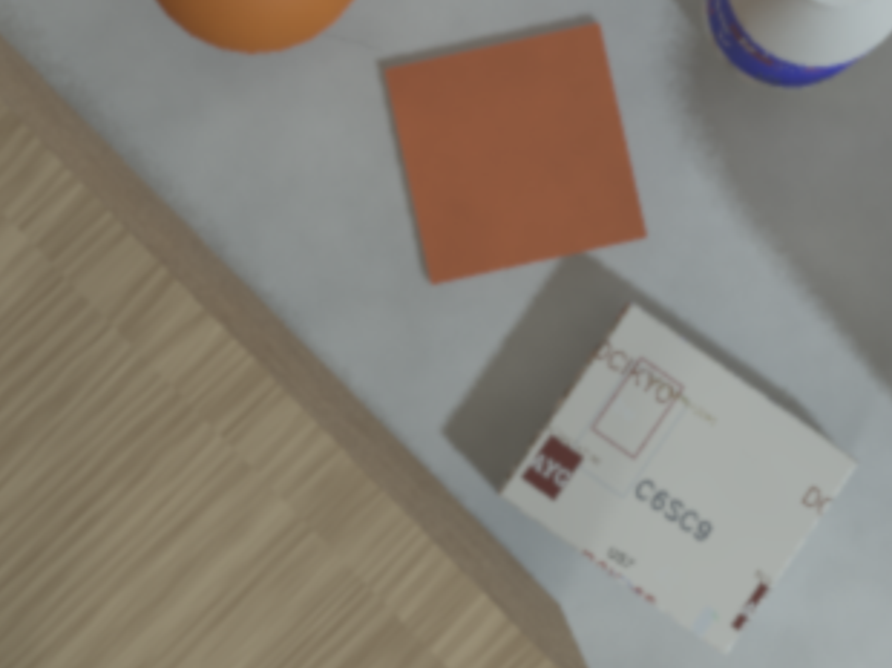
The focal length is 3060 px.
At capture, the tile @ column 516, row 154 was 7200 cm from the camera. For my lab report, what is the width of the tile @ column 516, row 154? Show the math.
7200 cm can't be right, so I'll go by the picture.
Distance from the camera ~ 92.3 cm
Edge pixels: (410, 176), (621, 130)
Apparent size = sqrt((621 - 410)**2 + (176 - 130)**2) = 216 px
Actual size = distance from the camera * apparent size / focal length = 92.3 * 216 / 3060 = 6.5 cm
